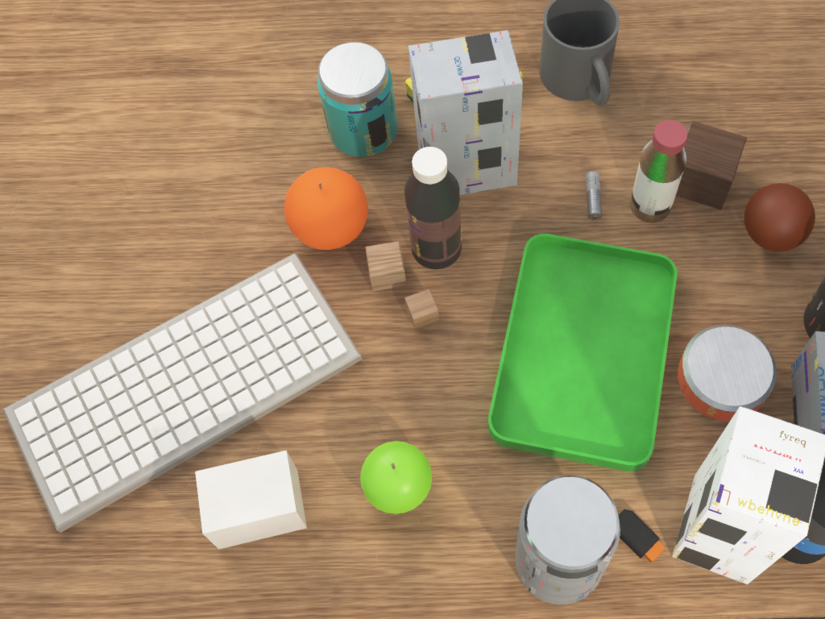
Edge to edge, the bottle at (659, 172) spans 4.1 cm.
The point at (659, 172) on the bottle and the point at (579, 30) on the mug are 24 cm apart.
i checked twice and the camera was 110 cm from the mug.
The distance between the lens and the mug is 110 cm.
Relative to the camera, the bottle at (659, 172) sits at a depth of 94.4 cm.
